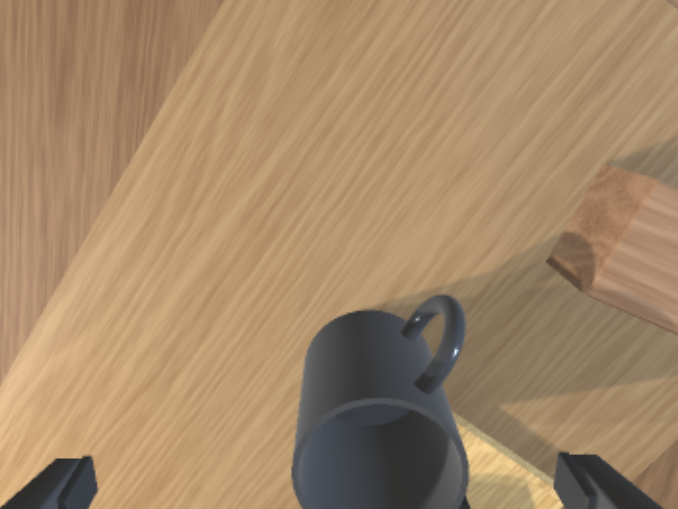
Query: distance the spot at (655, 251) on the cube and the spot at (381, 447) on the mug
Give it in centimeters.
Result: 17.6
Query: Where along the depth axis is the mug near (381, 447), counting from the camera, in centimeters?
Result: 34.9
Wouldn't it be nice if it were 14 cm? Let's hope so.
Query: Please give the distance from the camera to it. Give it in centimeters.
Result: 34.9
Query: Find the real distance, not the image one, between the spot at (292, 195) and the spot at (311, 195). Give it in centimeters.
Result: 1.1
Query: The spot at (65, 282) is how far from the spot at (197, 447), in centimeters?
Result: 13.5
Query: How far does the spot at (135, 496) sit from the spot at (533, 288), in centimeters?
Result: 29.1
